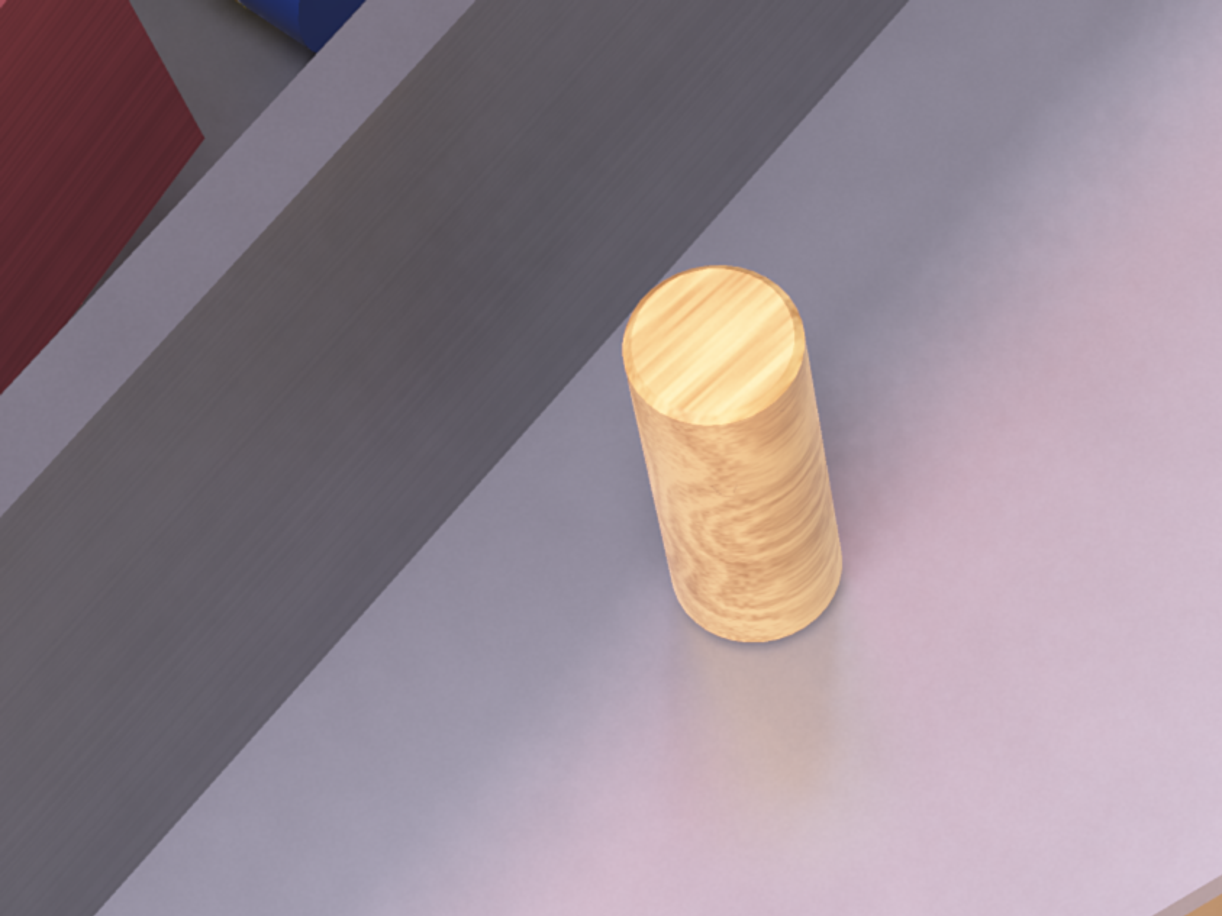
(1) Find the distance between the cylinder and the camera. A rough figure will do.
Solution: That's 40 inches.
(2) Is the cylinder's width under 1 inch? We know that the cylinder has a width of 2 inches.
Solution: Nope.
